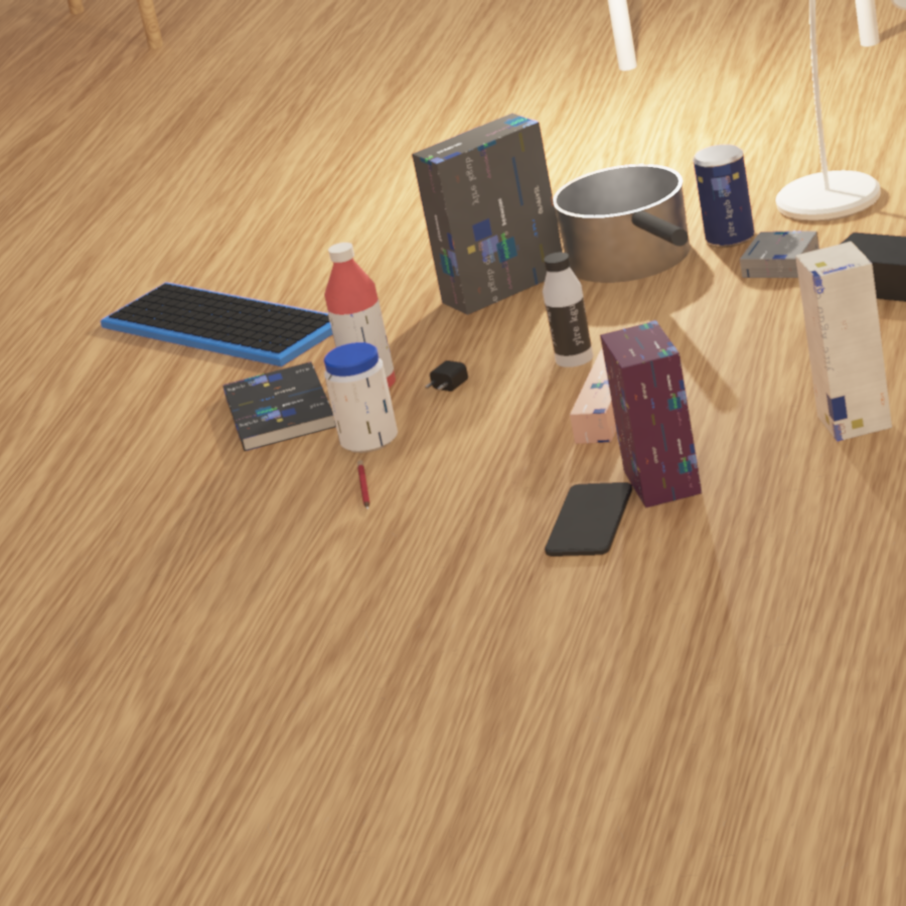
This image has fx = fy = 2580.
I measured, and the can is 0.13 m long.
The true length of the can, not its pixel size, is 0.13 m.
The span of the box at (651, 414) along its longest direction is 0.19 m.
